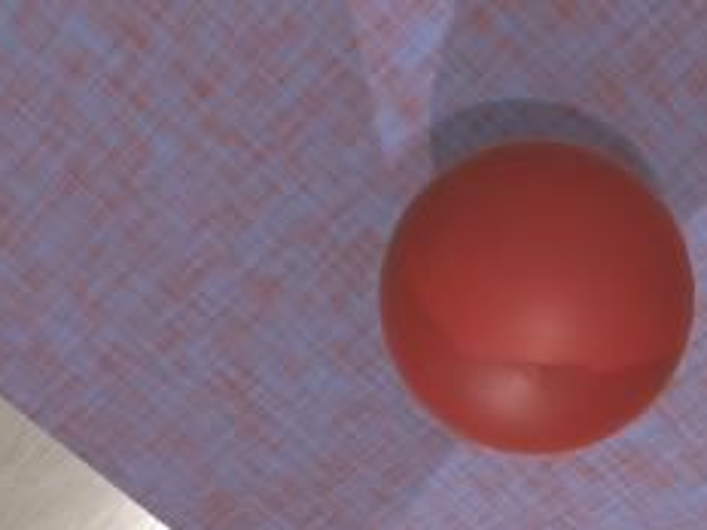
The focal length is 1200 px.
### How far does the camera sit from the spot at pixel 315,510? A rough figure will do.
11 inches.

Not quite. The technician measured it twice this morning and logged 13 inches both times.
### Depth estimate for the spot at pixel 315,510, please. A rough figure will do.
13 inches.

